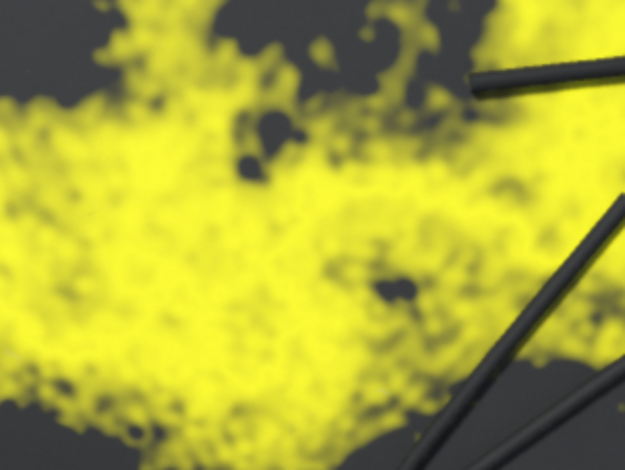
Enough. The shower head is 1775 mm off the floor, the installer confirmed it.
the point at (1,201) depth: 210 mm
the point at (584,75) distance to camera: 192 mm
